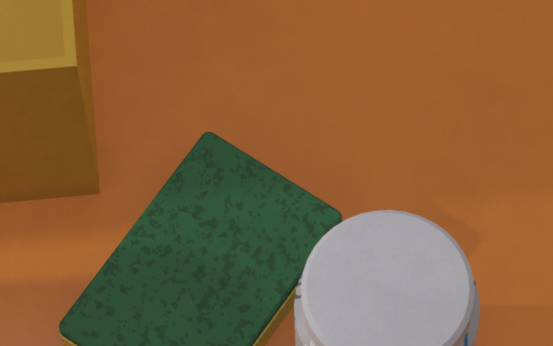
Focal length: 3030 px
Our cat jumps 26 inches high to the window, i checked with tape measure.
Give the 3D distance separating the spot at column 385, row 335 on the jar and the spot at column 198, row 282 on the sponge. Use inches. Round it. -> approx 5 inches
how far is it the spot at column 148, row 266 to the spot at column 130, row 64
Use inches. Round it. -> Roughly 4 inches in a straight line.
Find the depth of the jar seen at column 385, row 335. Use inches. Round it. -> Maybe 43 inches.
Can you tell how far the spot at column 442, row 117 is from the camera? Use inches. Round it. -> Depth: 49 inches.
